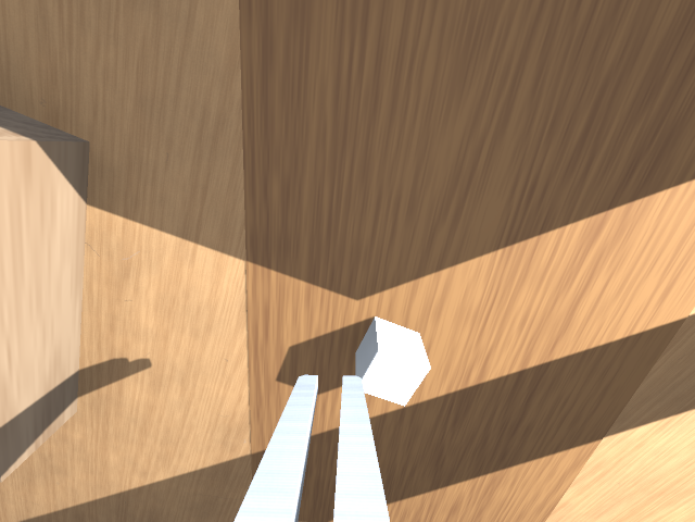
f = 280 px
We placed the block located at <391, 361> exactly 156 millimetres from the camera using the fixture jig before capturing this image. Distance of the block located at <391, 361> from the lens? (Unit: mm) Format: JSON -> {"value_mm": 156}
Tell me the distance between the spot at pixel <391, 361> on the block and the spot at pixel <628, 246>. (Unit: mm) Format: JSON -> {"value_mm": 151}
